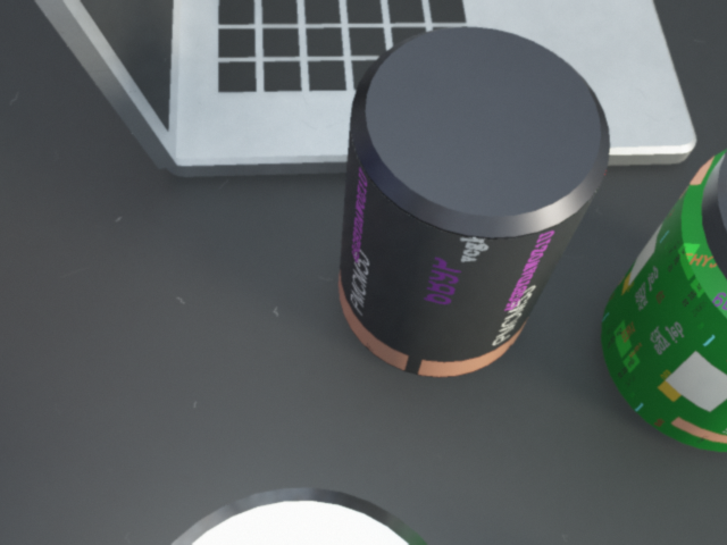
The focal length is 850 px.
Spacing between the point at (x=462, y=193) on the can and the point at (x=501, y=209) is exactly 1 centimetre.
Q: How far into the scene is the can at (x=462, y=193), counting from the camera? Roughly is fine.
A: 20 centimetres
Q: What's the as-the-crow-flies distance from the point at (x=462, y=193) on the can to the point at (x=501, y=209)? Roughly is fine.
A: 1 centimetre
